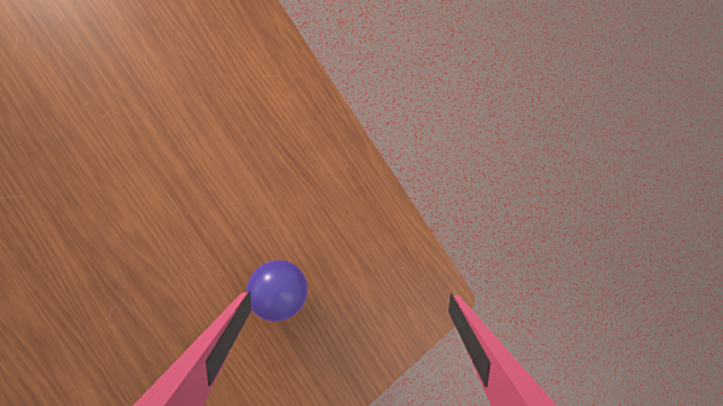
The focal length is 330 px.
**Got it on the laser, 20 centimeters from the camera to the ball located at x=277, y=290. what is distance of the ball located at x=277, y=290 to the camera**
20 centimeters

